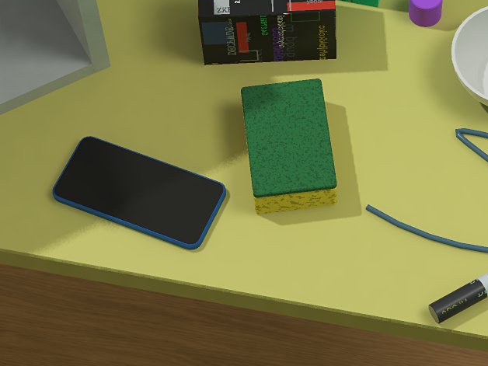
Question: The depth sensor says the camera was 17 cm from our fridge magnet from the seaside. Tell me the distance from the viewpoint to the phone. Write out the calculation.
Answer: Actual size ≈ 14.4 cm
Endpoints: (66, 165), (213, 219)
Size in the image = √((213 - 66)² + (219 - 165)²) = 157 px
Focal length ≈ 1670 px
Depth = focal length × actual size / size in the image = 1670 × 14.4 / 157 = 153.2 cm
